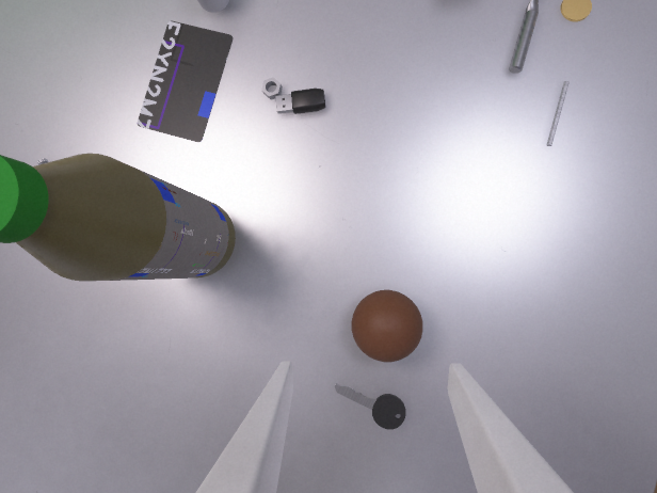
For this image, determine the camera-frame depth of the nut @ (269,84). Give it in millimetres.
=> 317
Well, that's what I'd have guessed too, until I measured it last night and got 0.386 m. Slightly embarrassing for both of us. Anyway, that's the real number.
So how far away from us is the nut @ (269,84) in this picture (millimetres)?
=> 386
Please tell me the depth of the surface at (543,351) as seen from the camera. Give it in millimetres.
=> 352
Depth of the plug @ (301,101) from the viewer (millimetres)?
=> 374
